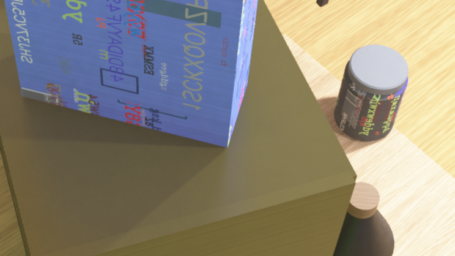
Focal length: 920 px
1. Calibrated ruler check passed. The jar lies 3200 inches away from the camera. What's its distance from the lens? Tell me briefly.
3200 inches can't be right. It looks like about 46.4 inches.
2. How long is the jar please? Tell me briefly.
close to 5.3 inches
